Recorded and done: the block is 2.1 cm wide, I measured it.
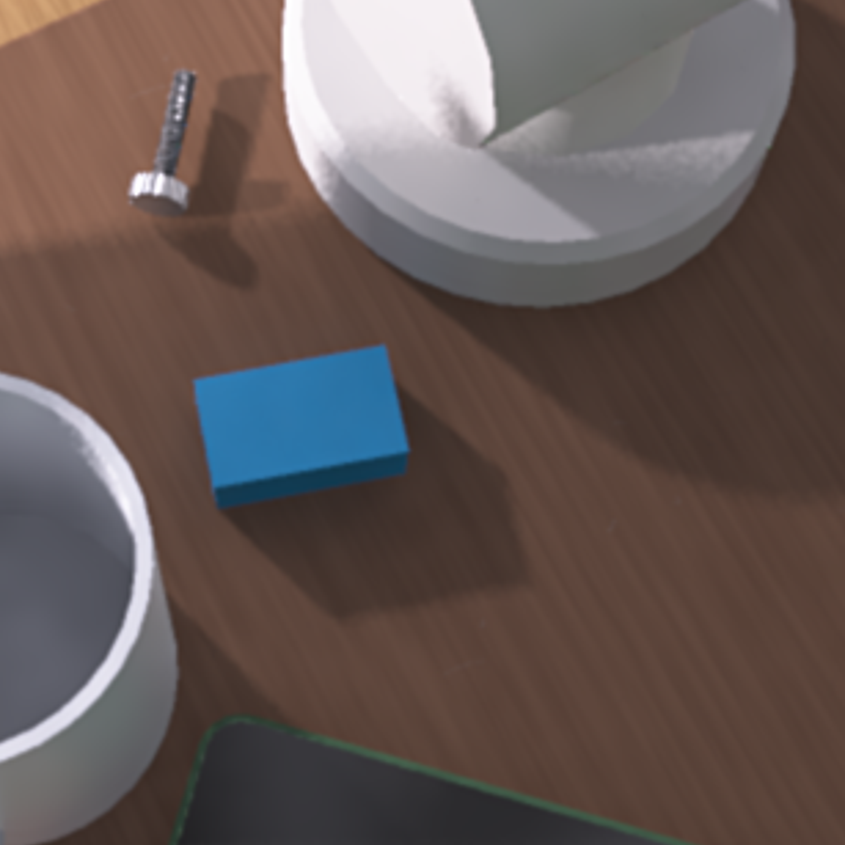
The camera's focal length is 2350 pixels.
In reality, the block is 2.1 cm wide.
